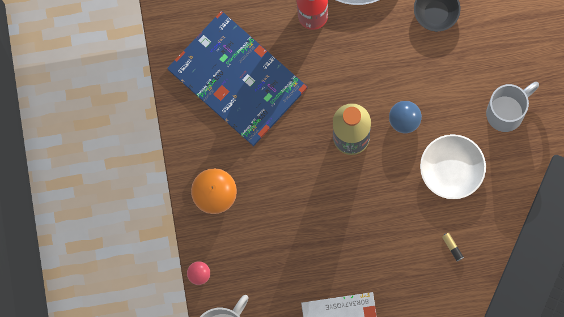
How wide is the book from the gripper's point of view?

About 0.14 meters.

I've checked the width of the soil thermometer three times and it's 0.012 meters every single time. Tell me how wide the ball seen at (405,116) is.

About 0.05 meters.

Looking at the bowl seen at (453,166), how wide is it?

About 0.11 meters.

